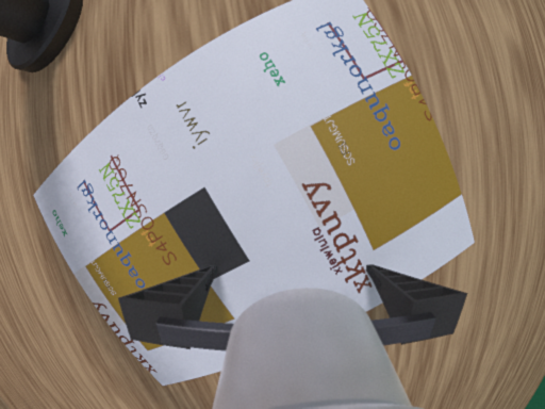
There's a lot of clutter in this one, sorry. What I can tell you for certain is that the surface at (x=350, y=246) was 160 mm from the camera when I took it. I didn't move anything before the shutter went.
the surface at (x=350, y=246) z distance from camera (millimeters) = 160
